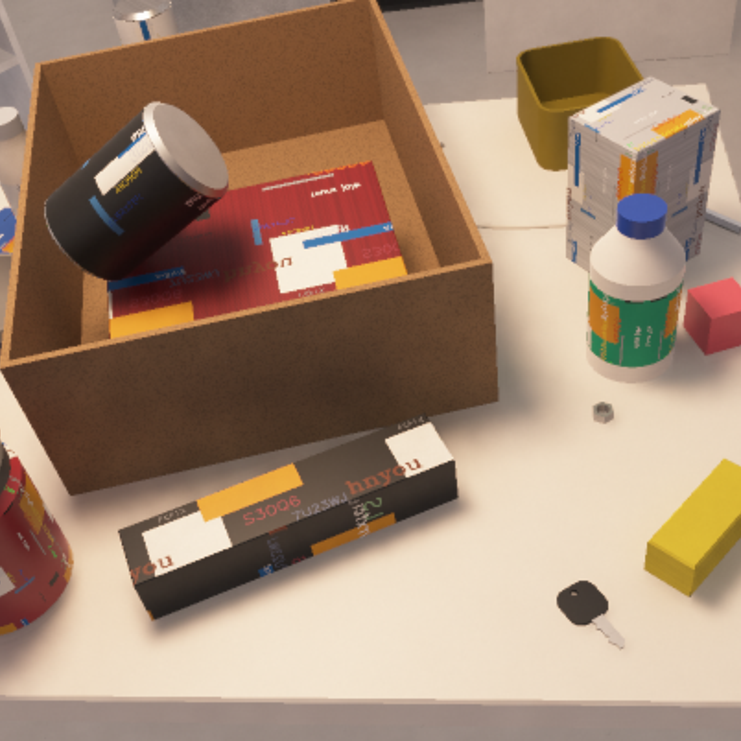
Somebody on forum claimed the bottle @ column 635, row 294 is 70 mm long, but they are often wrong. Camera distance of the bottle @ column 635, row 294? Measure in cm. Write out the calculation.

Physical span ≈ 12.8 cm
Edges: (630, 382), (641, 195)
Apparent span = √((641 - 630)² + (382 - 195)²) = 187 px
Focal length ≈ 980 px
Depth = focal length · physical span / apparent span = 980 · 12.8 / 187 = 67.1 cm
